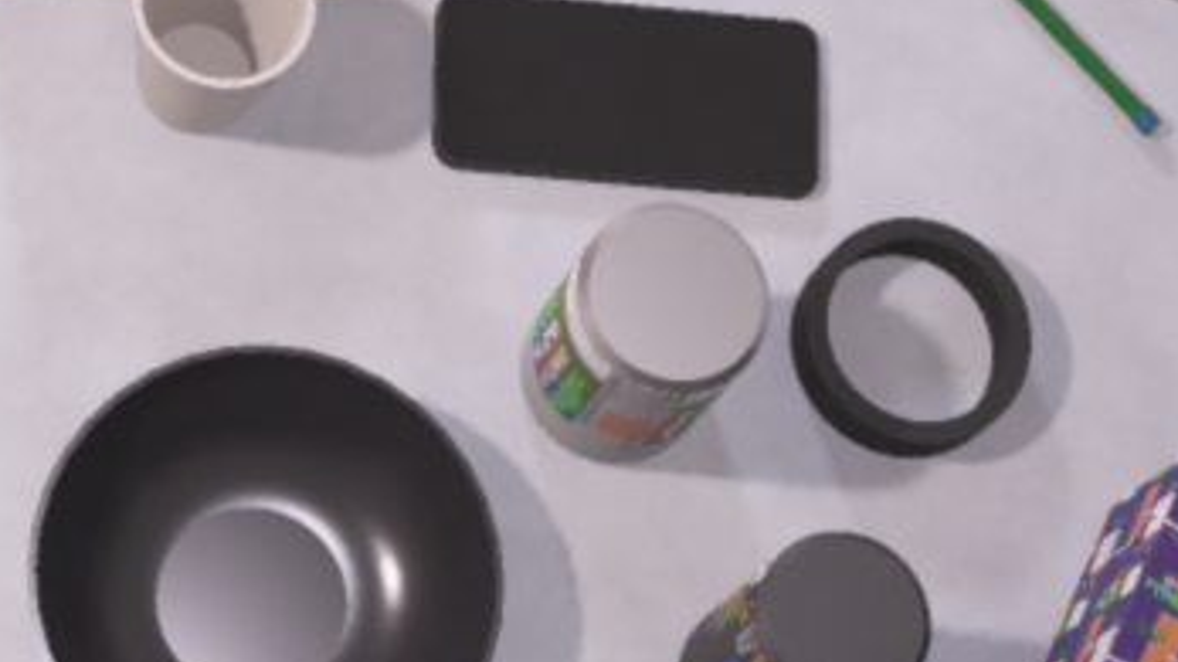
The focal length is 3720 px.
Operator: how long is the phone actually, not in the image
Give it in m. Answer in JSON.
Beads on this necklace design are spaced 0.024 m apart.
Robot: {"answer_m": 0.16}
